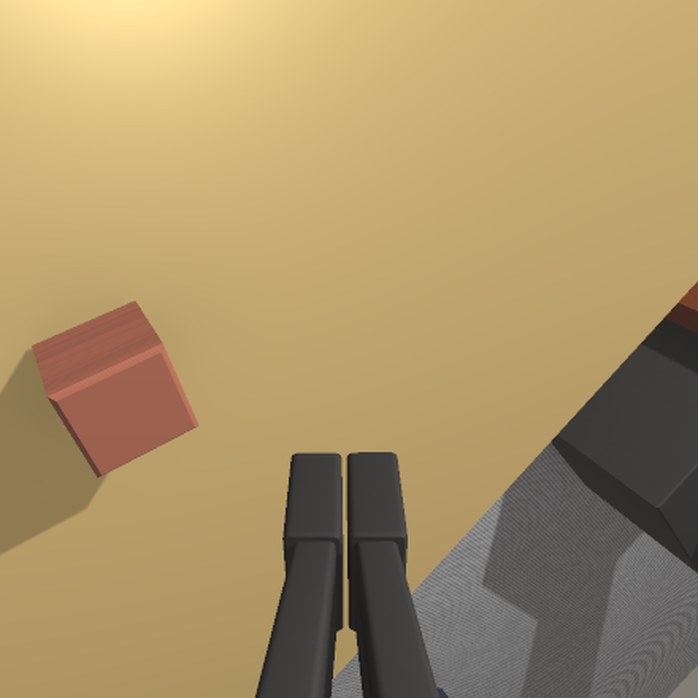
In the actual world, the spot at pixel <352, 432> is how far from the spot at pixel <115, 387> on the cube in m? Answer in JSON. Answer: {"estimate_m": 0.112}
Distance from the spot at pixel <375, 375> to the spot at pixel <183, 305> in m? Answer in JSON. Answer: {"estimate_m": 0.082}
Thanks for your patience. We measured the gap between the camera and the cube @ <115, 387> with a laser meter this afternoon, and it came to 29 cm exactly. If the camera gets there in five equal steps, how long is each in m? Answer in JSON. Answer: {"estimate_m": 0.058}
